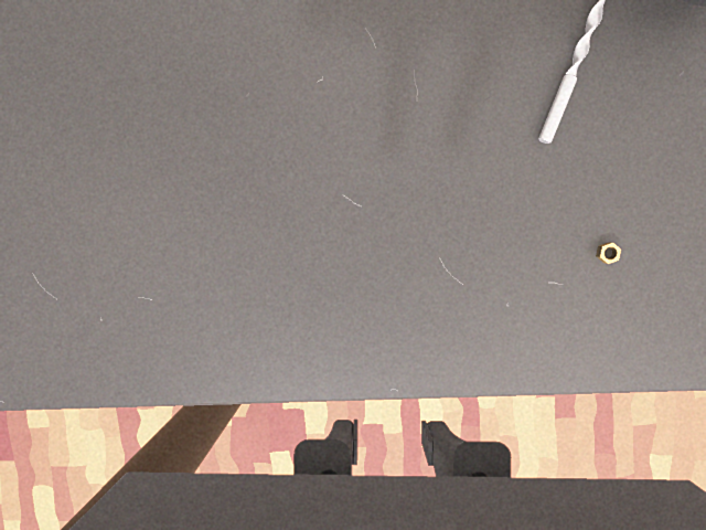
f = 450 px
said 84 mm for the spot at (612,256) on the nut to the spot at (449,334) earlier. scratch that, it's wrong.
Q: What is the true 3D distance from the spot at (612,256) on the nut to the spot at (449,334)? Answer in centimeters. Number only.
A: 9.4
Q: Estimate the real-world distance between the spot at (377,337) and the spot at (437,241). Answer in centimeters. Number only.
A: 6.1
